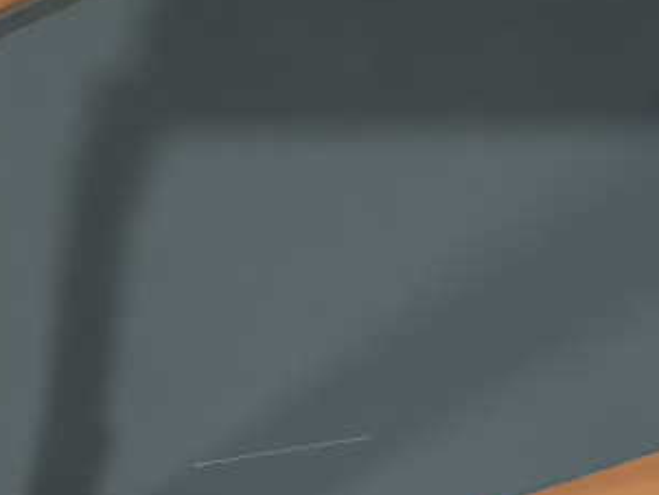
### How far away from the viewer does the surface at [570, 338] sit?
I'd say 116 millimeters.

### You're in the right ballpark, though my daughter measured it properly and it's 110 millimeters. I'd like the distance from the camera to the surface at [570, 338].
110 millimeters, going by the figure you gave.

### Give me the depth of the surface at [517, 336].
That's 111 millimeters.

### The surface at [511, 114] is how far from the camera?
The depth is 100 millimeters.

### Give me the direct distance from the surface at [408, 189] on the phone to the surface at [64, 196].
It comes to 34 millimeters.

